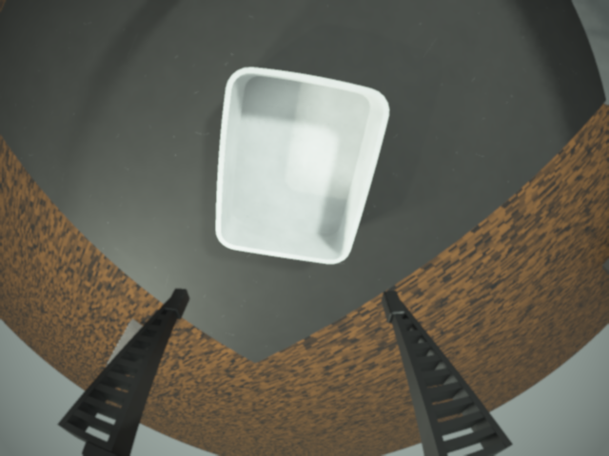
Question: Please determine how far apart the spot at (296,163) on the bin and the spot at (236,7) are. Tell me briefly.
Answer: The spot at (296,163) on the bin and the spot at (236,7) are 253 mm apart.

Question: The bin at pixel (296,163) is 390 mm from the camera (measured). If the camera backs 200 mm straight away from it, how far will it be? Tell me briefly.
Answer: It works out to 590 mm.

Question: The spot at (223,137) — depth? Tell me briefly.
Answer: The camera sees the spot at (223,137) at a depth of 302 mm.

